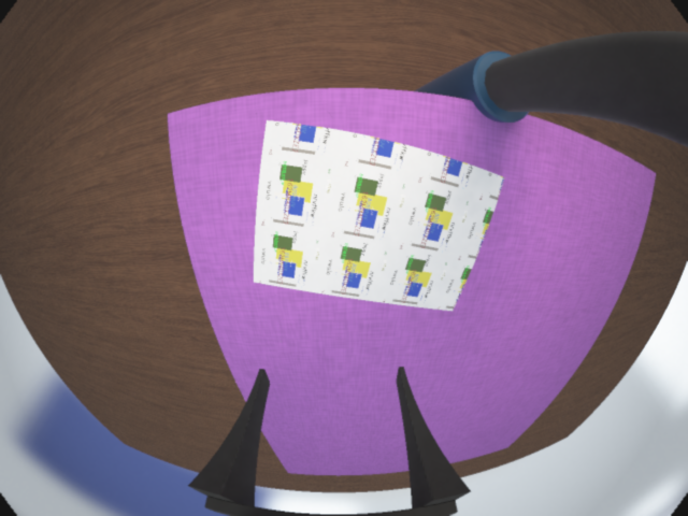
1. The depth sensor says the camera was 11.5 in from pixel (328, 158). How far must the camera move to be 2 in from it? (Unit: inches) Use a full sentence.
Going by the figure you gave, it's 9.5 in.
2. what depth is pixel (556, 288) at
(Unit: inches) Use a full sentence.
Measured from the camera, pixel (556, 288) is 15.2 in away.
